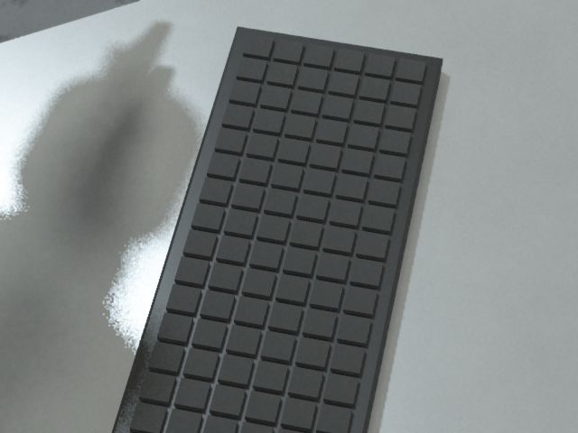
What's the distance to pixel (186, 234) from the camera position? 915 mm
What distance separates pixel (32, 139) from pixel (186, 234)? 127 mm
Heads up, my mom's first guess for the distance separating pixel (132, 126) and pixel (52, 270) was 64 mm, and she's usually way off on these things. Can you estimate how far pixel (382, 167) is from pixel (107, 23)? 214 mm
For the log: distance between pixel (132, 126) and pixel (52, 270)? 112 mm
